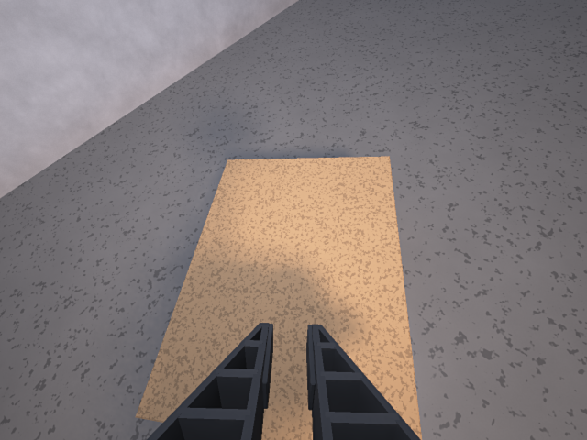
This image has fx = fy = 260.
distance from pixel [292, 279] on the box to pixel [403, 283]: 2.8 in
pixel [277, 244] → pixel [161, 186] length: 9.1 in
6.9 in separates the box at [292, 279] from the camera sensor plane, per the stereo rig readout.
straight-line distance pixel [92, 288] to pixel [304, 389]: 10.1 in
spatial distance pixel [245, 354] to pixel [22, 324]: 11.9 in
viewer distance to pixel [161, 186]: 13.5 in
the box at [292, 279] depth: 6.9 in
